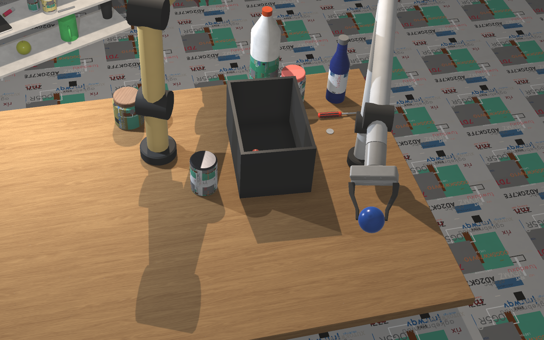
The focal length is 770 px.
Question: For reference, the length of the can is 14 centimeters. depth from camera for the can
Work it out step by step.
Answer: Physical size ≈ 14.0 cm (given)
Edges: (203, 151), (203, 196)
Size in the image = 196 − 151 = 45 px
Distance = focal length × physical size ÷ size in the image = 770 × 14.0 ÷ 45 = 239.6 cm
